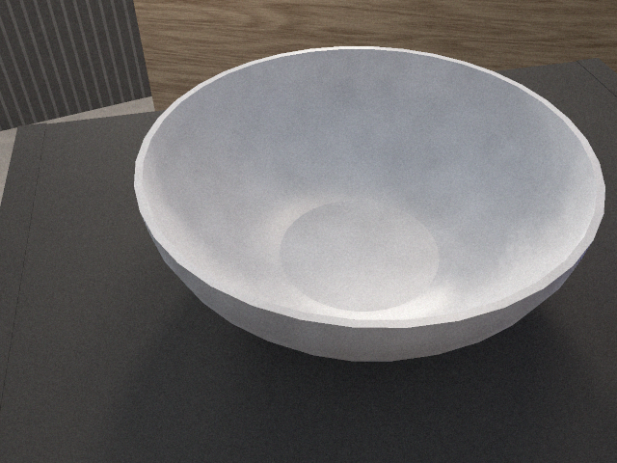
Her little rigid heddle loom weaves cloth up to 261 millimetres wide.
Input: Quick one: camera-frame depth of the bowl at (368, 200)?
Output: 316 millimetres
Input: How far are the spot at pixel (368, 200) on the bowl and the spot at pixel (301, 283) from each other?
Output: 65 millimetres
